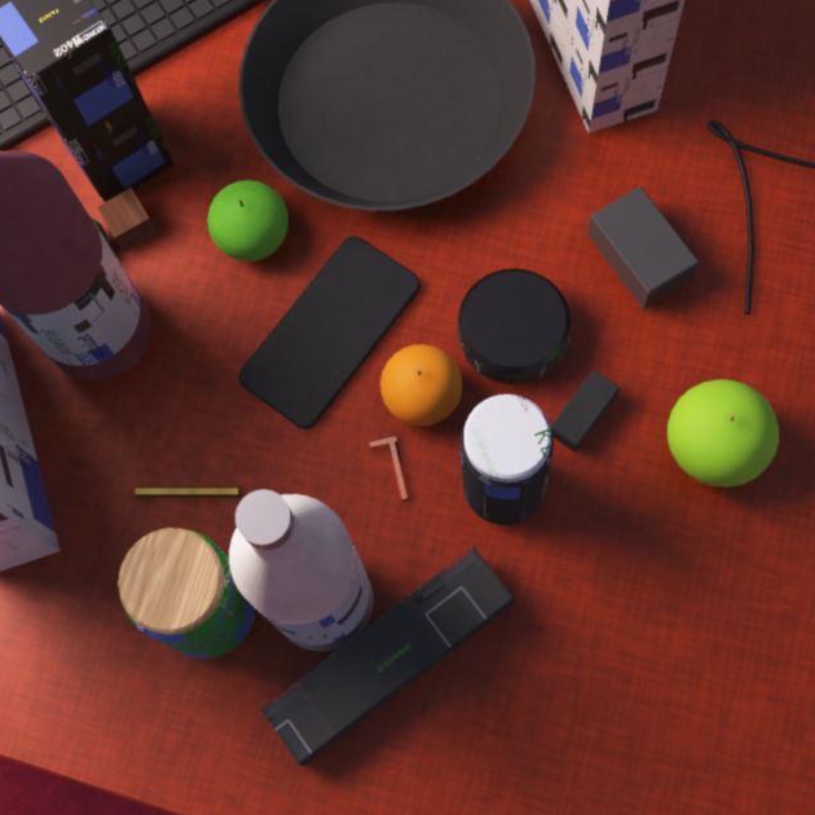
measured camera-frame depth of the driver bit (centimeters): 106.5
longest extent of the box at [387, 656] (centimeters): 18.8
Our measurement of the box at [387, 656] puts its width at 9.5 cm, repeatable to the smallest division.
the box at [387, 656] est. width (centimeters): 9.5
